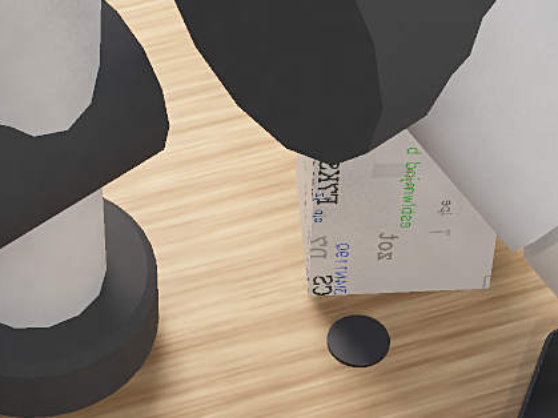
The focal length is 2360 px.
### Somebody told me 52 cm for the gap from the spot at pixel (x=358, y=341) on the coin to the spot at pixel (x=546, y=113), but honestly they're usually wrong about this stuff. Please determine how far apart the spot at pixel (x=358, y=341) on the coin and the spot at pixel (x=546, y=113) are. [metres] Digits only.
0.48

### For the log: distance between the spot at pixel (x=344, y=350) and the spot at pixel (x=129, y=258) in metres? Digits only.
0.096

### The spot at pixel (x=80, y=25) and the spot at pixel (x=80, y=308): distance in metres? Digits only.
0.16

